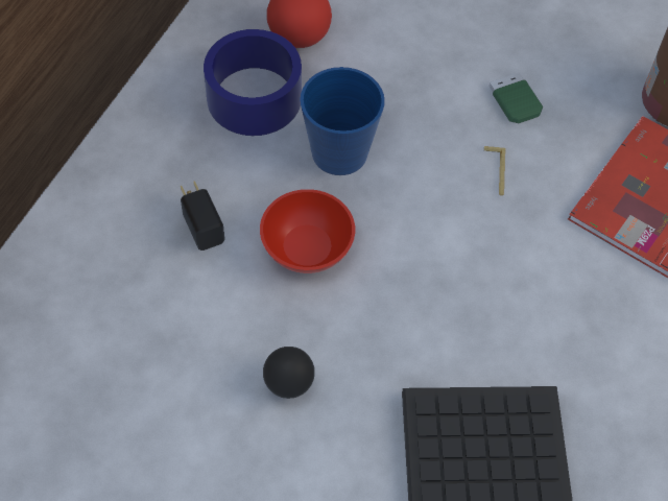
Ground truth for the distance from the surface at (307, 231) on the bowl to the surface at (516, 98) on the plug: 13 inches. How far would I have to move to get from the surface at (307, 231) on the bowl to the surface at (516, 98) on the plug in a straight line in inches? Going straight from the surface at (307, 231) on the bowl to the surface at (516, 98) on the plug covers 13 inches.
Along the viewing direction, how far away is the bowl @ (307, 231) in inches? Measured from the camera, the bowl @ (307, 231) is 53.3 inches away.
